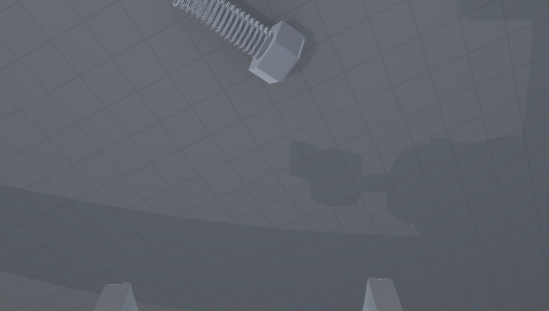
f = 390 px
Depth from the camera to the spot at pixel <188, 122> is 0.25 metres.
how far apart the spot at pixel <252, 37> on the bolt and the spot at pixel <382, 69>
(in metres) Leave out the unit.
0.08
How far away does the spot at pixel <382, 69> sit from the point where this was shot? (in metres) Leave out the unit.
0.24
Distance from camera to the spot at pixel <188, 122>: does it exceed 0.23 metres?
Yes.
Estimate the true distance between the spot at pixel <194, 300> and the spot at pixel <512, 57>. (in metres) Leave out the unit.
0.3
